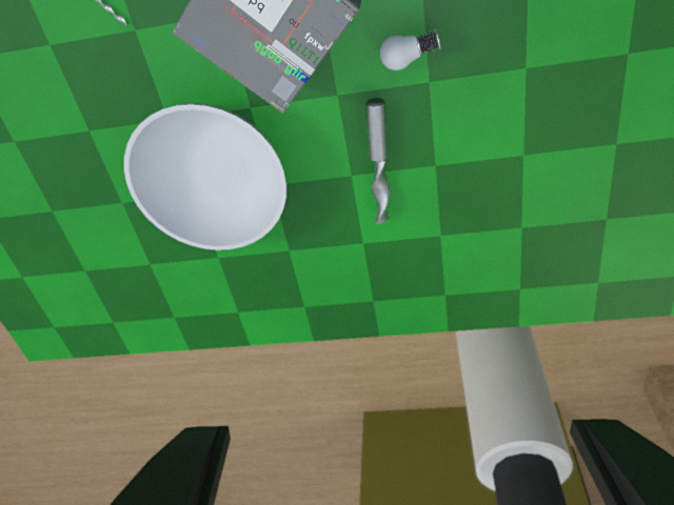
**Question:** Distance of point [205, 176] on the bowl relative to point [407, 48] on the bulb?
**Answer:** It comes to 161 millimeters.

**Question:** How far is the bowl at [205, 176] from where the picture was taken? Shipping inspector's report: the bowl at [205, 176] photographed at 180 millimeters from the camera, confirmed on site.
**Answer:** 180 millimeters from the camera.

